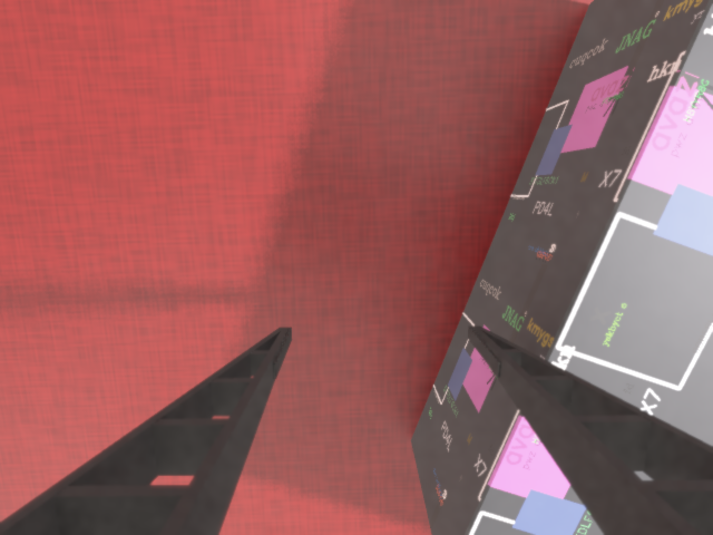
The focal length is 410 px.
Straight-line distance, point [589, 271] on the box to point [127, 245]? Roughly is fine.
I get 21 centimetres.
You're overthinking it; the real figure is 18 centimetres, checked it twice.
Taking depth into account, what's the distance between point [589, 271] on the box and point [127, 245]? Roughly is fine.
It comes to 18 centimetres.
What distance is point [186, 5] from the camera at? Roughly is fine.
The camera is 17 centimetres from point [186, 5].
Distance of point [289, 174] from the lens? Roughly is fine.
The camera is 18 centimetres from point [289, 174].
